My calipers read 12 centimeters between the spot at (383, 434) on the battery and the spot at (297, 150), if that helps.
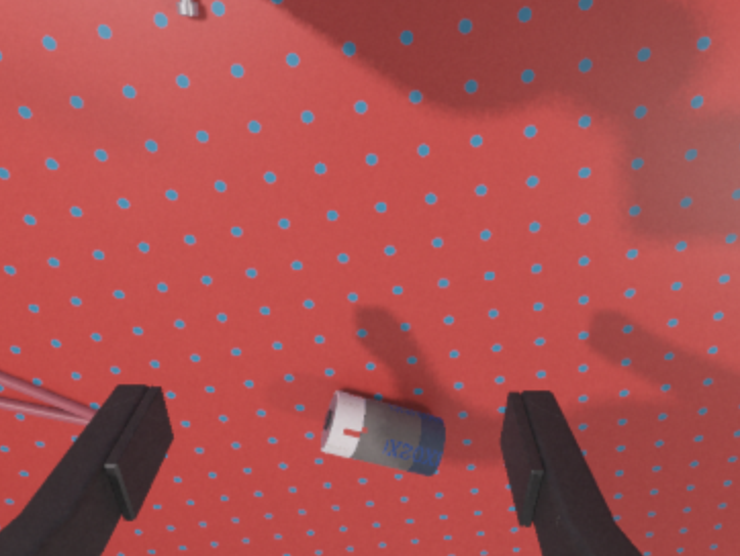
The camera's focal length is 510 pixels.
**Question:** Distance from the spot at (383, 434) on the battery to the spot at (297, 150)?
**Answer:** 12 centimeters

